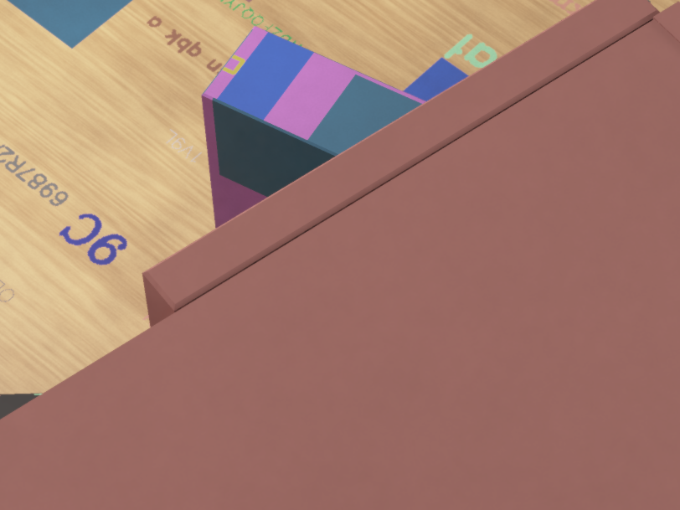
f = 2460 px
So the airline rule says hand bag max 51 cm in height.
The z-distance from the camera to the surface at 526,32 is 118 cm.
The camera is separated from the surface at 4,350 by 108 cm.
